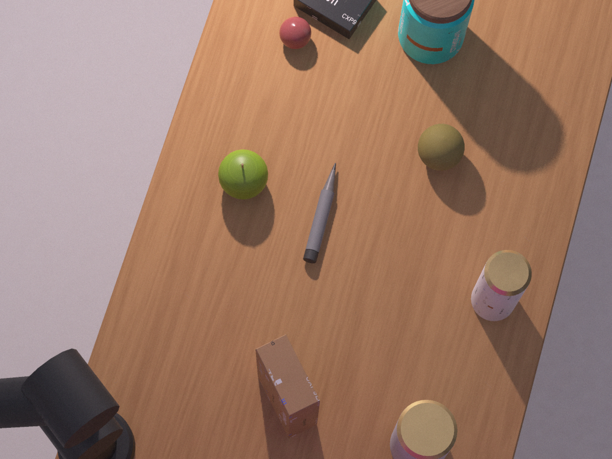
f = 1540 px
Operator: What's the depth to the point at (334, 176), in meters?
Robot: 1.86 m.
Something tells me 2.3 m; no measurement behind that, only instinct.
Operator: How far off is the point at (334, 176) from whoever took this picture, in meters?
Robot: 1.86 m.
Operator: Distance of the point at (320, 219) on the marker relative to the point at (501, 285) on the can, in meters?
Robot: 0.25 m.
